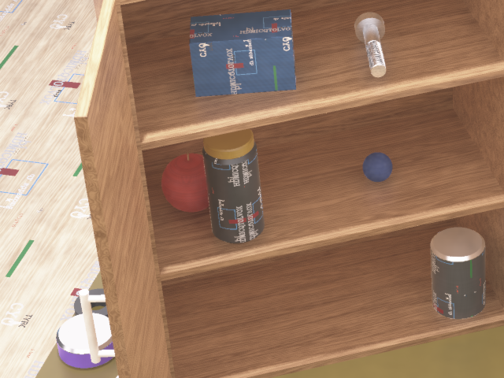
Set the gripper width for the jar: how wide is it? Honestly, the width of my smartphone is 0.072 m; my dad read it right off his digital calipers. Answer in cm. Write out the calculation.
Distance ~ 230.3 cm
Edges: (207, 190), (260, 184)
Span in pixels = sqrt((260 - 207)**2 + (190 - 184)**2) = 53 px
Focal length ~ 1810 px
Real span = distance * span in pixels / focal length = 230.3 * 53 / 1810 = 6.7 cm
